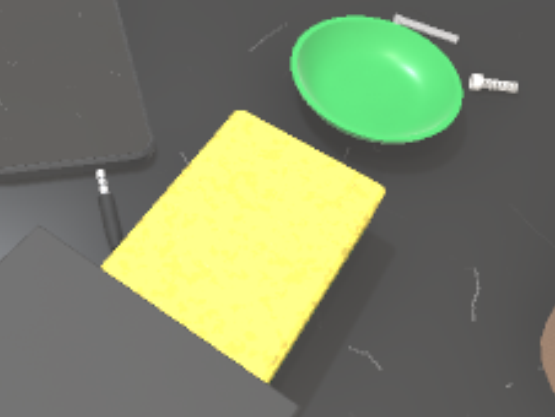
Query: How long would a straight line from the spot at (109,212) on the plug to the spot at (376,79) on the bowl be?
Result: About 156 mm, straight-line.
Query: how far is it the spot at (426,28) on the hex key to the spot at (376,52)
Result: 41 mm
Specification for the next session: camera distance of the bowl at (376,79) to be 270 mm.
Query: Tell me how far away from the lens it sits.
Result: The camera is 387 mm from the bowl at (376,79).
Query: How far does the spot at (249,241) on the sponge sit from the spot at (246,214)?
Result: approx 12 mm
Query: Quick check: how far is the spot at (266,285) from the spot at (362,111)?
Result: Roughly 131 mm.
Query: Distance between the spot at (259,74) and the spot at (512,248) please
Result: I get 141 mm.
